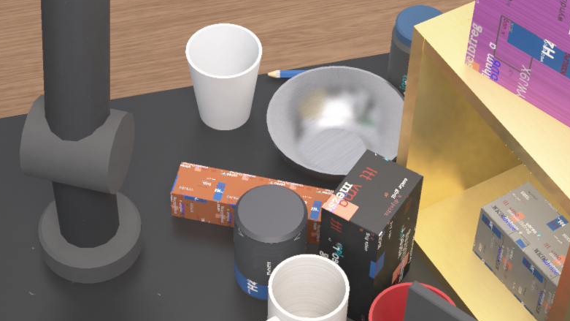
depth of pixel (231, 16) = 3.04 m.
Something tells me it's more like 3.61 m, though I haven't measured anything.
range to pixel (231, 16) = 3.04 m.
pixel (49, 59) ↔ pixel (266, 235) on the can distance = 0.27 m.
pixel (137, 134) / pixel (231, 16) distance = 1.47 m.
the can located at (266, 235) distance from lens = 1.37 m.
